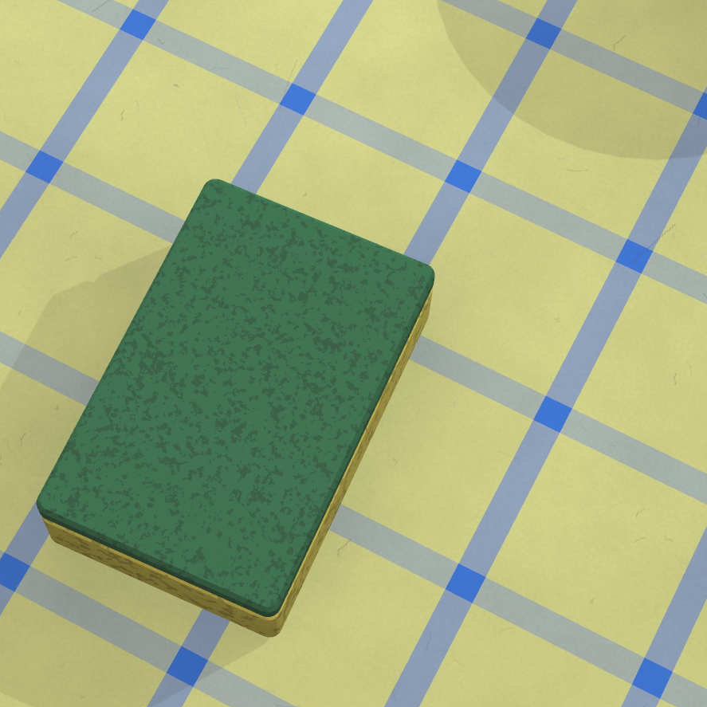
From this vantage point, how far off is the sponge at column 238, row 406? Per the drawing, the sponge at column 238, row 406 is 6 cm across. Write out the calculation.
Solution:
Actual size ≈ 6.0 cm, as given
Edges: (119, 346), (361, 459)
Apparent size = √((361 − 119)² + (459 − 346)²) = 267 px
Focal length ≈ 1820 px
Depth = focal length × actual size / apparent size = 1820 × 6.0 / 267 = 40.9 cm
